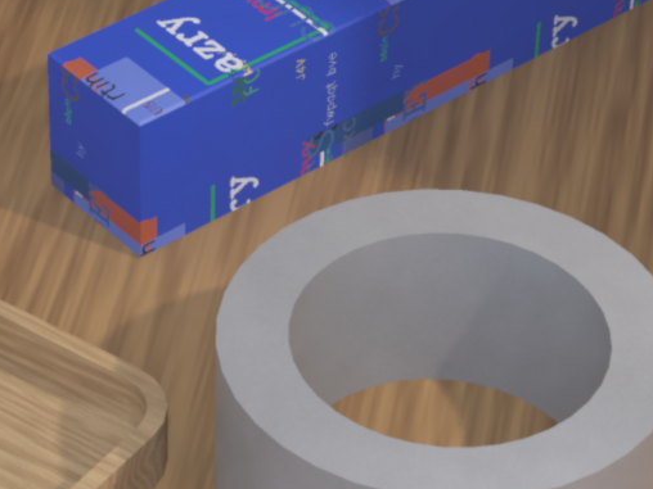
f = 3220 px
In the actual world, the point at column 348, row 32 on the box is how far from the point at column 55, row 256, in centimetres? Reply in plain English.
It's about 9.8cm.

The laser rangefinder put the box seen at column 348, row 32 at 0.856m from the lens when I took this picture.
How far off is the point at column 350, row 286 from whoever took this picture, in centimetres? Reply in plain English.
The camera is 78.5cm from the point at column 350, row 286.

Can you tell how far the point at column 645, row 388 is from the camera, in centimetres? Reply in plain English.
74.3cm.

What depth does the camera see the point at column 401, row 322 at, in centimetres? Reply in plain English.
The depth is 80.1cm.

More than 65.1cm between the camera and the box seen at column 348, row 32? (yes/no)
yes

